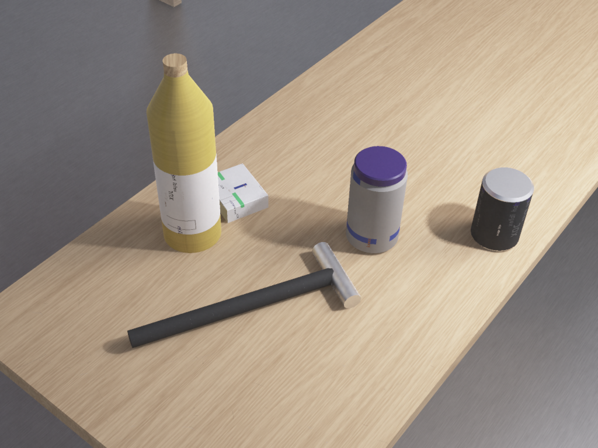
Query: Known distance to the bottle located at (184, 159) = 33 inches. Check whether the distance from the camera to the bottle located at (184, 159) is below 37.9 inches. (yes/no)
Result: Yes
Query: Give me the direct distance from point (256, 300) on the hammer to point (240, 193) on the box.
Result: Around 6.3 inches
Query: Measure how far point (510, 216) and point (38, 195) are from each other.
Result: Around 48.3 inches
